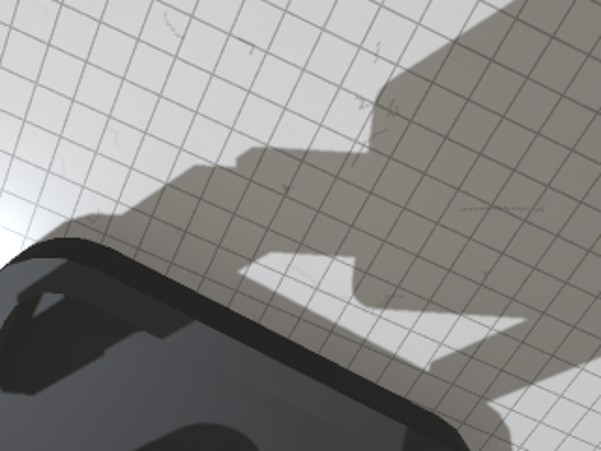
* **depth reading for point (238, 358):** 11 centimeters
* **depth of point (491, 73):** 12 centimeters
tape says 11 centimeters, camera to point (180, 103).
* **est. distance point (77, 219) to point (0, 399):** 5 centimeters
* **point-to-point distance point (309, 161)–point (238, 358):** 4 centimeters
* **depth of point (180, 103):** 11 centimeters
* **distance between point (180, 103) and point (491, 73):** 6 centimeters
